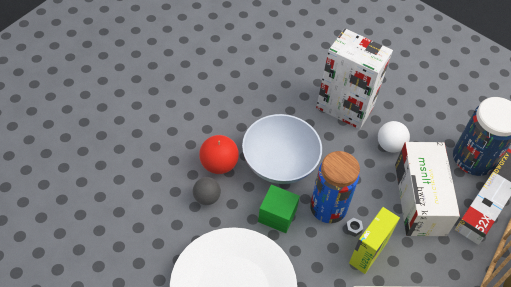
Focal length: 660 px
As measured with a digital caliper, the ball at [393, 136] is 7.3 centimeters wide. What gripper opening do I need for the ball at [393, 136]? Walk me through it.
Physical span = 7.3 cm (given)
Answer: 7.3 cm
